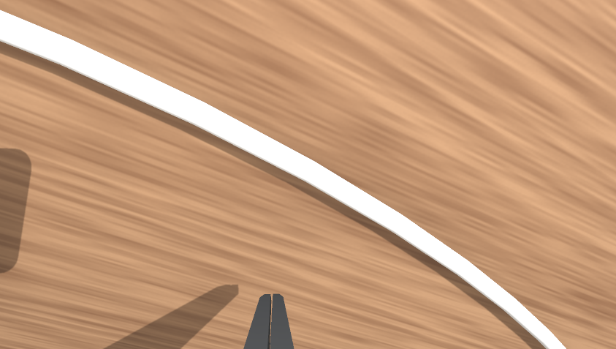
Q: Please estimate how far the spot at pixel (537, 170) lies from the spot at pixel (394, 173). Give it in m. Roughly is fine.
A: 0.04 m.
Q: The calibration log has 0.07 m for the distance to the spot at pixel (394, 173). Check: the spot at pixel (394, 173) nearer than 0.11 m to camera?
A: Yes.
